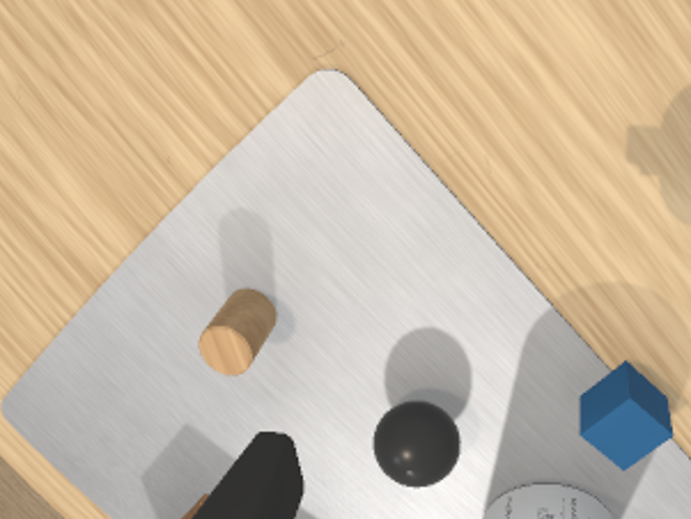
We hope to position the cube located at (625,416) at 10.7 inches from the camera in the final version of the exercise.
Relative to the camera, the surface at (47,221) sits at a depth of 16.1 inches.
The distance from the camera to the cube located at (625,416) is 13.1 inches.
